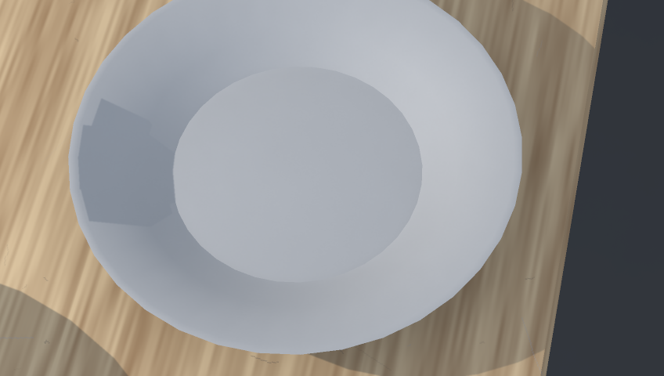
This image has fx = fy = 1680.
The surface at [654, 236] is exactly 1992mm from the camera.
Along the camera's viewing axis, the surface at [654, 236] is 1992mm out.
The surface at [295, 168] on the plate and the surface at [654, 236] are 1189mm apart.
